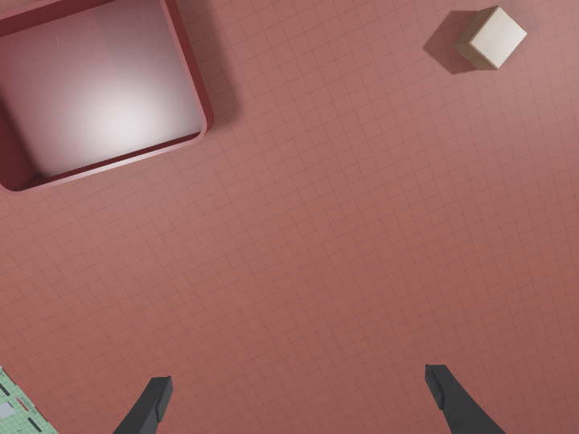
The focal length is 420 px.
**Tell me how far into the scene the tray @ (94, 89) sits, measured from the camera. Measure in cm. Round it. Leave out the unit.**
35

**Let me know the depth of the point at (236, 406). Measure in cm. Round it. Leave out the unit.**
47

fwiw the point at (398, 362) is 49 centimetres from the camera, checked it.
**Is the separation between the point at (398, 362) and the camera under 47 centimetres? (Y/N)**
N.

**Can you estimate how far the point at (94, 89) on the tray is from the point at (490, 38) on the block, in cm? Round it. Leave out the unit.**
34

